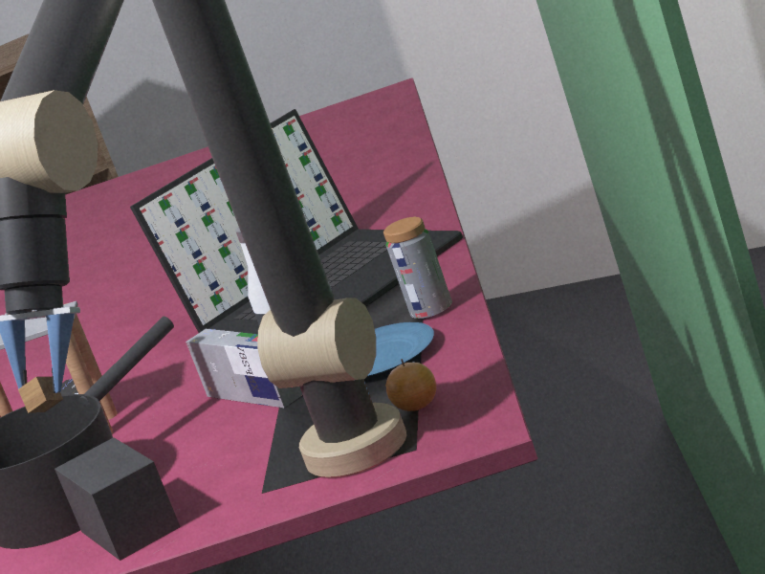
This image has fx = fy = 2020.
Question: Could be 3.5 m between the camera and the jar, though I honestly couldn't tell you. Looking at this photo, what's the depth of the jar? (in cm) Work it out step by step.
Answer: Physical size: about 6.0 cm
Edges: (397, 275), (438, 261)
Apparent size = sqrt((438 - 397)^2 + (275 - 261)^2) = 43 px
Depth = focal length * physical size / apparent size = 2020 * 6.0 / 43 = 281.9 cm
